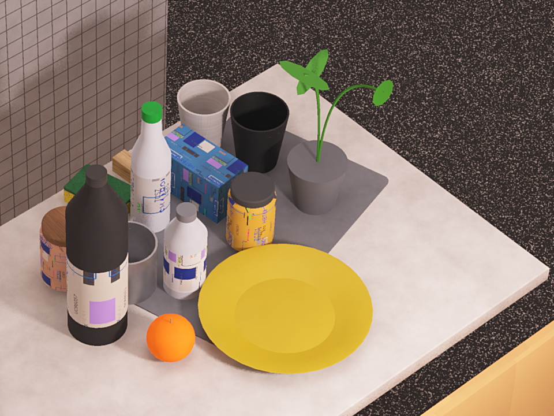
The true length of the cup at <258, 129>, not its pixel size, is 0.12 metres.
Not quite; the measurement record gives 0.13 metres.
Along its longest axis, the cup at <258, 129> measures 0.13 metres.
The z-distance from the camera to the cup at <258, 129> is 4.08 metres.
